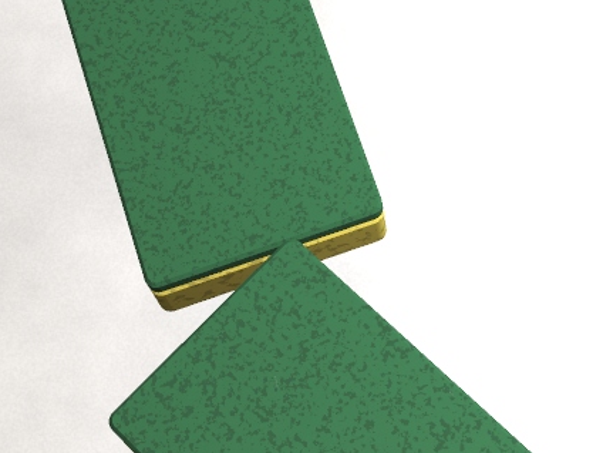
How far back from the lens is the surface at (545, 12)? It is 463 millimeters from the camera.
463 millimeters
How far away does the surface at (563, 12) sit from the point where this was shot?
About 462 millimeters
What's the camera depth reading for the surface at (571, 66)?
About 457 millimeters
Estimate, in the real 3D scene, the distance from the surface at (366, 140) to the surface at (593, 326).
About 82 millimeters
